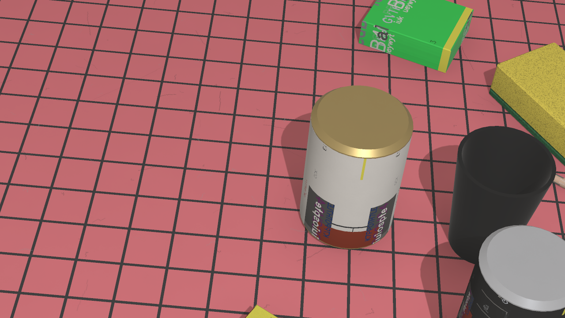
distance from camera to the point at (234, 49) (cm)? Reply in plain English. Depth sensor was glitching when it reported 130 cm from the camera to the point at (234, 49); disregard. Along the camera's viewing axis, the point at (234, 49) is 90 cm out.
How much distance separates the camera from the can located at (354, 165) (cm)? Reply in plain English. The can located at (354, 165) sits 68 cm from the camera.
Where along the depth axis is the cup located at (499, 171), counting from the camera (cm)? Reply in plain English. Measured from the camera, the cup located at (499, 171) is 75 cm away.
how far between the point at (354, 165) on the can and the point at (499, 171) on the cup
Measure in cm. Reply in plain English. The 3D distance between the point at (354, 165) on the can and the point at (499, 171) on the cup comes to 14 cm.
